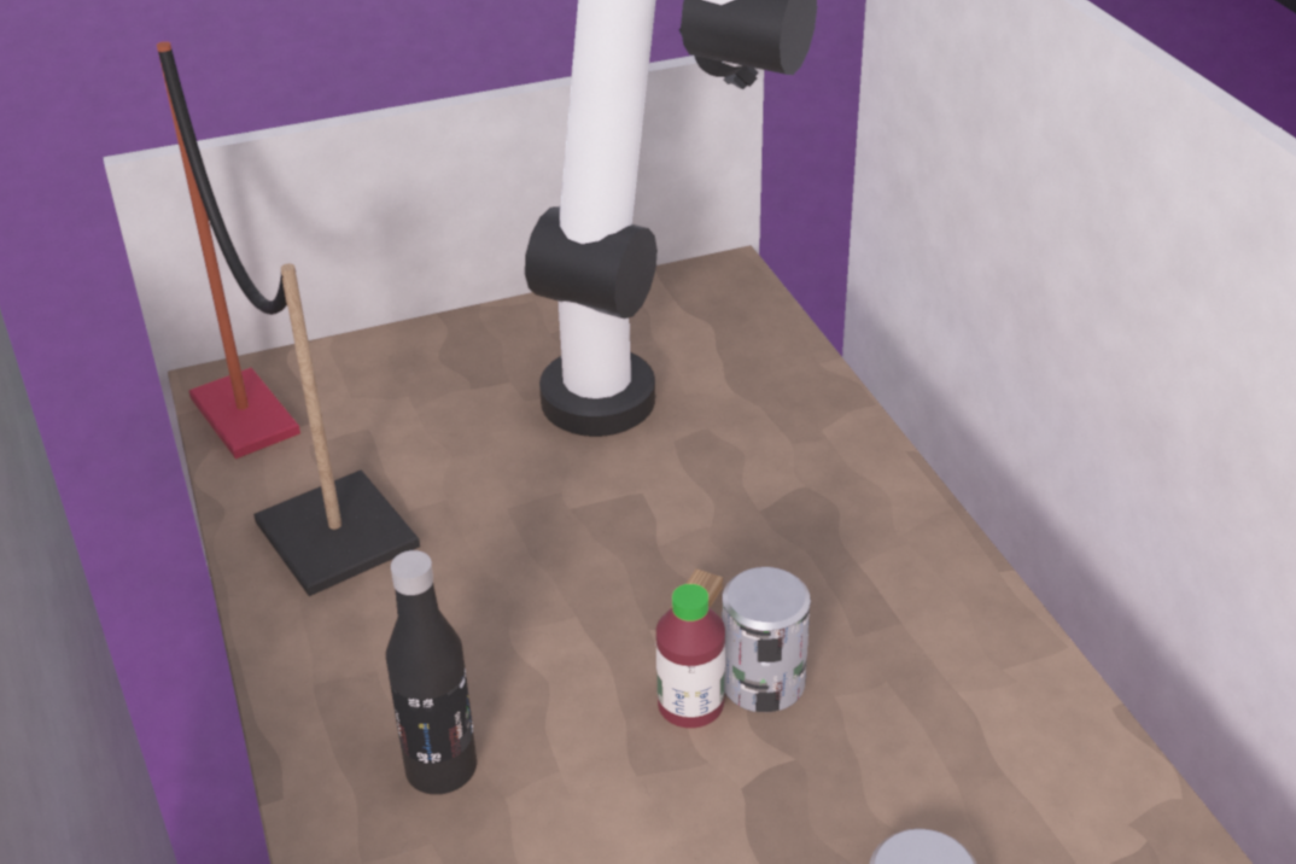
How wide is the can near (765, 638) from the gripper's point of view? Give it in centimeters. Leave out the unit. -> 6.9
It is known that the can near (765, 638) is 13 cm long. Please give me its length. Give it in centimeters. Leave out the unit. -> 13
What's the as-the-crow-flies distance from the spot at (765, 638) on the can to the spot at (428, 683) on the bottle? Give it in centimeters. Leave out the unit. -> 28.8
